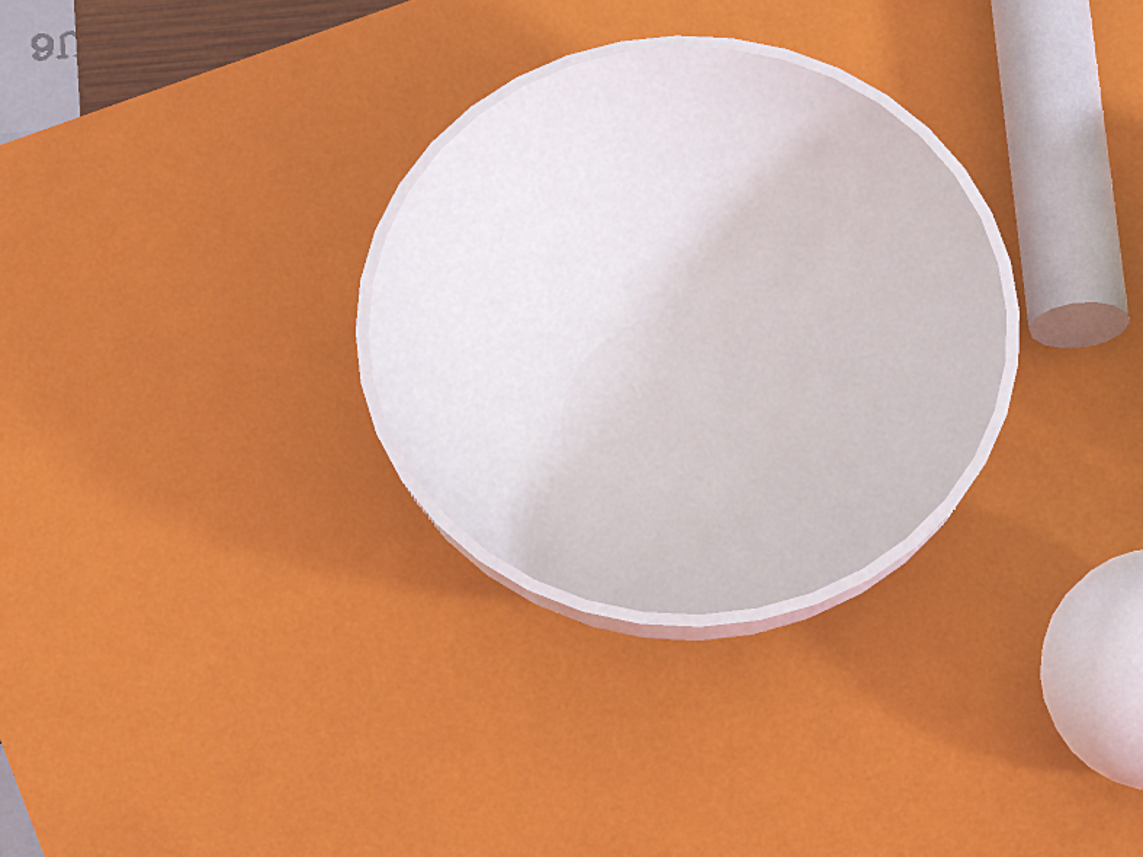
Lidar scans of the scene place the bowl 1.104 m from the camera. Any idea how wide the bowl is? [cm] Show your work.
Distance from the camera = 110.4 cm (as stated)
Edges: (466, 112), (910, 556)
Apparent size = √((910 - 466)² + (556 - 112)²) = 628 px
Focal length ≈ 4590 px
True size = distance from the camera × apparent size / focal length = 110.4 × 628 / 4590 = 15.1 cm
